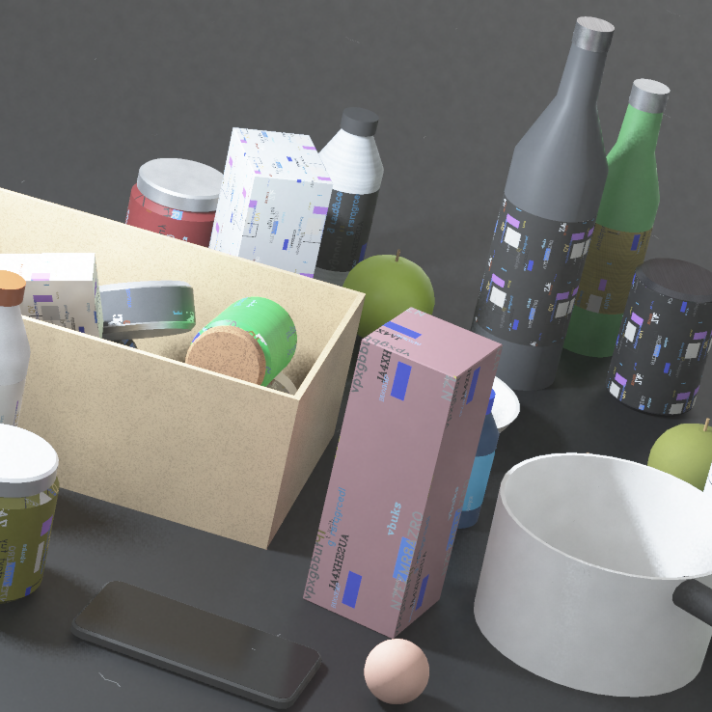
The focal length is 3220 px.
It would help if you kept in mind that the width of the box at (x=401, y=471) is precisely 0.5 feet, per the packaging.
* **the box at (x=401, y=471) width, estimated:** 0.5 feet
